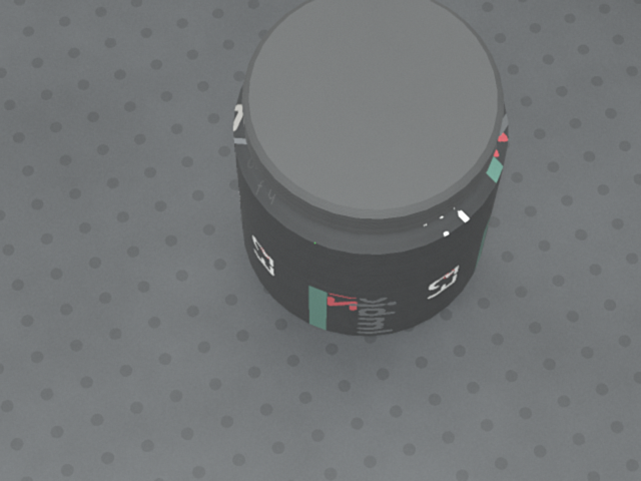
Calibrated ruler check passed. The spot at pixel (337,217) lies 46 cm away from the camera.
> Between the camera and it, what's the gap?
46 cm
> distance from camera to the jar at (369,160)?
46.2 cm
